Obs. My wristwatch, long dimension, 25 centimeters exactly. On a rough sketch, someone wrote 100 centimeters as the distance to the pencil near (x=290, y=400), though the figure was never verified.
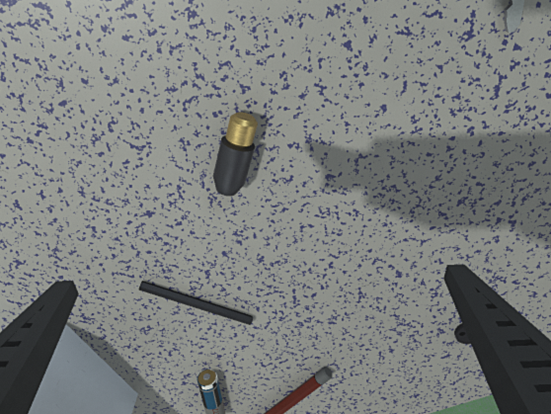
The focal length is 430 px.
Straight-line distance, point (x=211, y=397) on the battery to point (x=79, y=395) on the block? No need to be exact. 9 centimeters
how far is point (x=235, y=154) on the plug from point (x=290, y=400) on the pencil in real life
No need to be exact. 21 centimeters
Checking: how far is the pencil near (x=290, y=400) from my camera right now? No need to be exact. 32 centimeters
